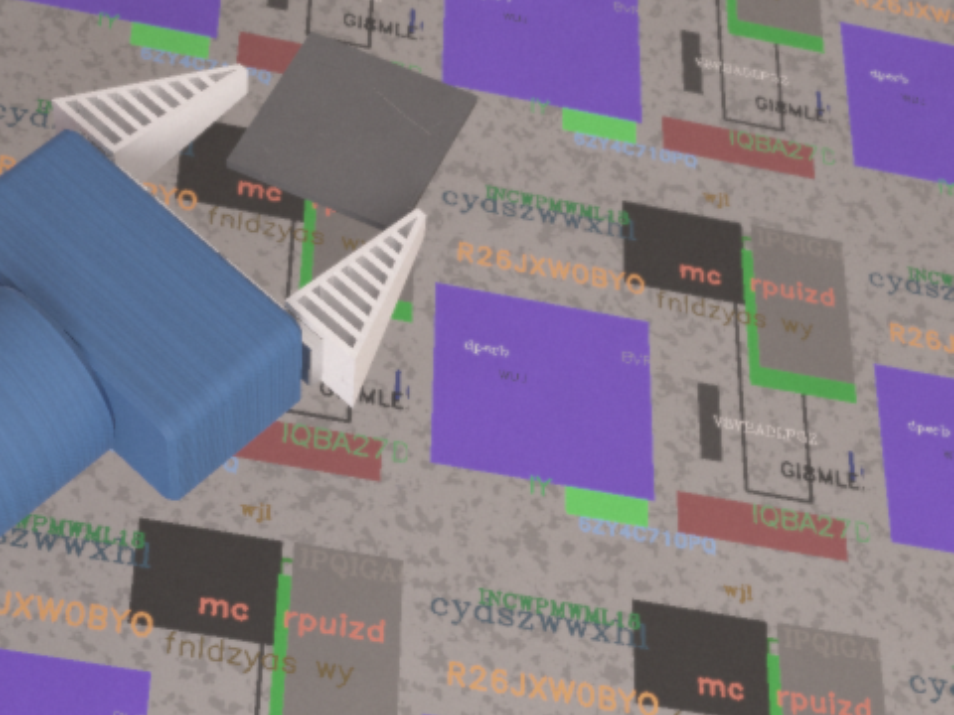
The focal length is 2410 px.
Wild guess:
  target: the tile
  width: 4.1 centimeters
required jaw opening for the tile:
6.4 centimeters
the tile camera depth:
82.4 centimeters
